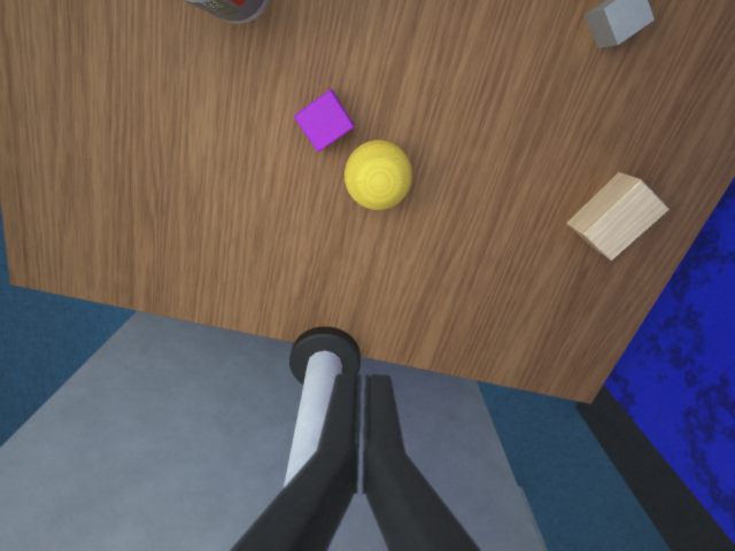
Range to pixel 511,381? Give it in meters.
about 0.551 m
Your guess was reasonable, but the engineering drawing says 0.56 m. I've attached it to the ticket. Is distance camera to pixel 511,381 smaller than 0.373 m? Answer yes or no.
no
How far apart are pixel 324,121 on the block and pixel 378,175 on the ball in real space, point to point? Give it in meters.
about 0.076 m
